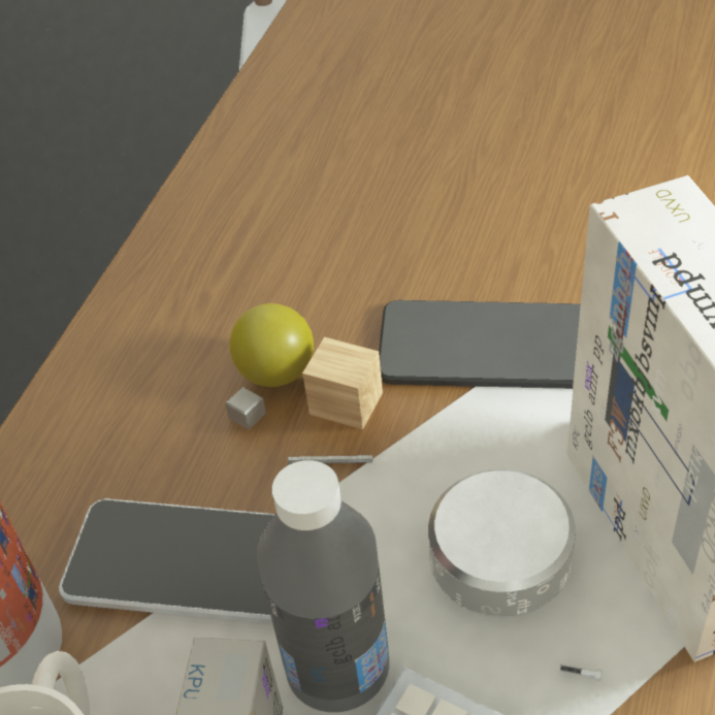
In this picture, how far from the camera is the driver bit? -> 0.767 meters
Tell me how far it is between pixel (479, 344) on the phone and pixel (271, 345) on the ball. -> 0.142 meters
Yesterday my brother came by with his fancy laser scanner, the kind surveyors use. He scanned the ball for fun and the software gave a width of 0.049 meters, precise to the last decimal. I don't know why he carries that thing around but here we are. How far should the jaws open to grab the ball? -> 0.049 meters
